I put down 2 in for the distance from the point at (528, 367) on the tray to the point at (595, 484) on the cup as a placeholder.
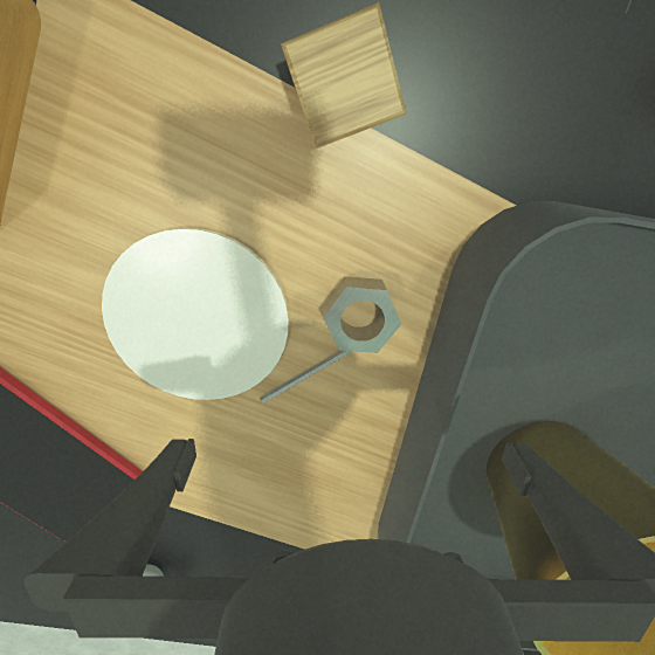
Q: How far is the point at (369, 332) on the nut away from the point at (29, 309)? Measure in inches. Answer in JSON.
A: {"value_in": 6.7}
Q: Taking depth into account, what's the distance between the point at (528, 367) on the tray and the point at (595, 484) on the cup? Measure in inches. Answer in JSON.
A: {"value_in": 2.5}
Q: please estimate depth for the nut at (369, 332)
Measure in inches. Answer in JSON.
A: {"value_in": 8.2}
